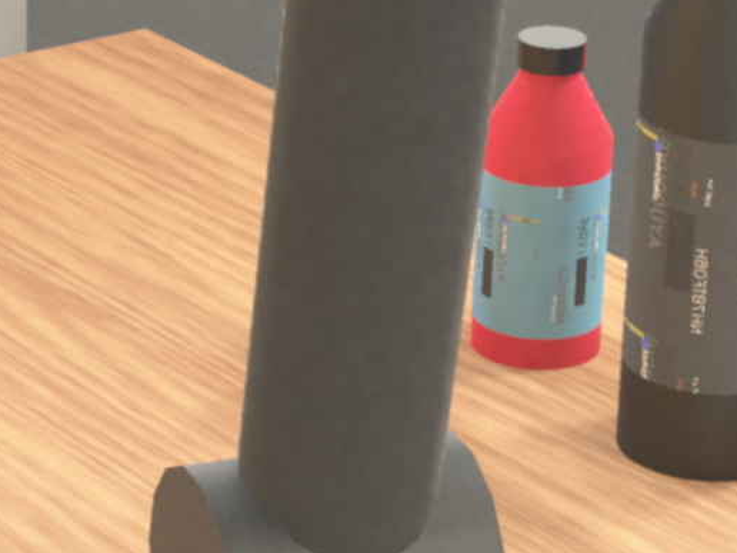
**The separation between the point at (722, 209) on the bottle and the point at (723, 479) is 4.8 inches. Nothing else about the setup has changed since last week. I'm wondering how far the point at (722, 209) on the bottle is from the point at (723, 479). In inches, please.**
4.8 inches.

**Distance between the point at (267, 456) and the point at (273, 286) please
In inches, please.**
Roughly 2.2 inches.

